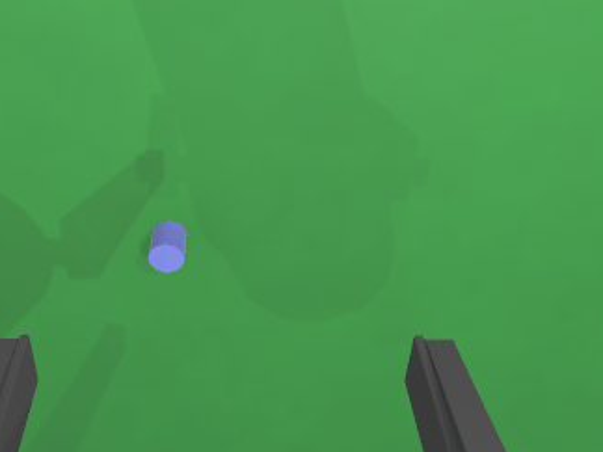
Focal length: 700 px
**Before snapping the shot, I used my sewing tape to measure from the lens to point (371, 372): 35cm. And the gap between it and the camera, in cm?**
35cm

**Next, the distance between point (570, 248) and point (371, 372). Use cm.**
10.8cm

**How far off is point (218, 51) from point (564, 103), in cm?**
12.9cm

